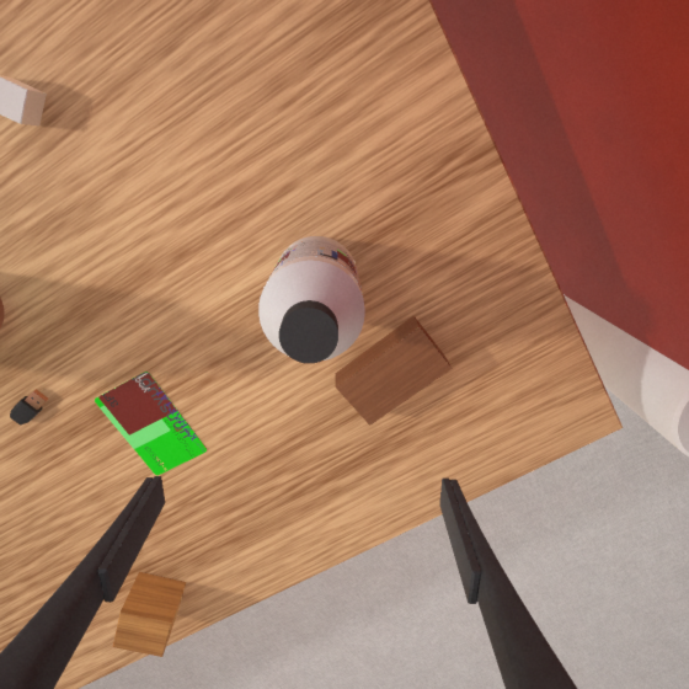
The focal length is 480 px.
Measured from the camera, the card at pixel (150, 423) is 40 cm away.
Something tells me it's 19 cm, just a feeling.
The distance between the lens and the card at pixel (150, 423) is 40 cm.
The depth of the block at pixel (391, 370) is 36 cm.
